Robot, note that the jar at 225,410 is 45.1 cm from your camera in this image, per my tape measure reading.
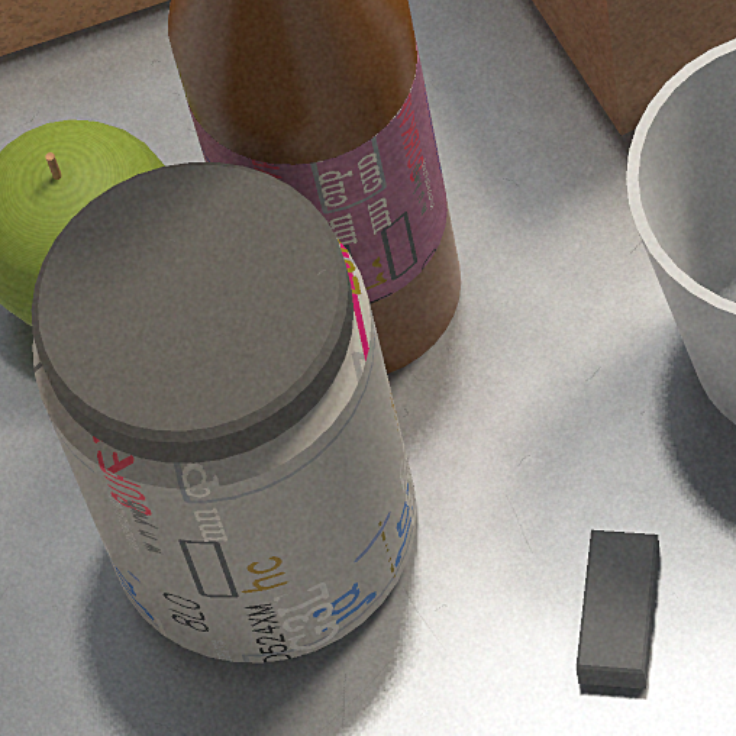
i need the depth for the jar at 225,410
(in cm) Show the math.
Distance ≈ 45.1 cm (given)
So the depth is 45.1 cm.
